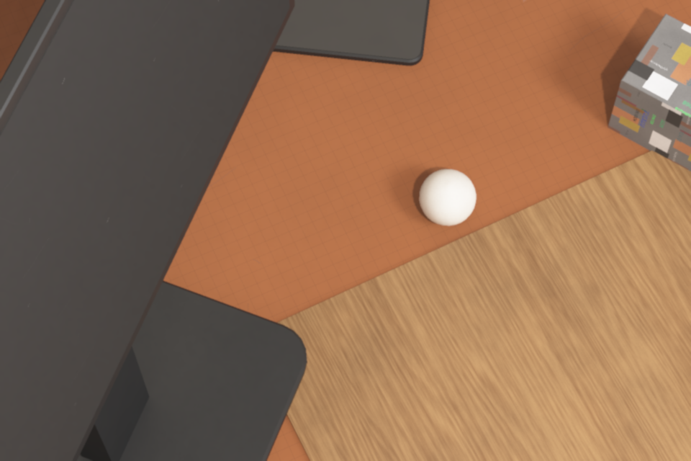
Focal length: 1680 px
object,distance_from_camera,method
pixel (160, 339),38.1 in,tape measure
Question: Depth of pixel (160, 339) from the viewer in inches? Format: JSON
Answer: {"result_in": 38.1}

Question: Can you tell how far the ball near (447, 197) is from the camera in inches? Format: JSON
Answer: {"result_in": 38.6}

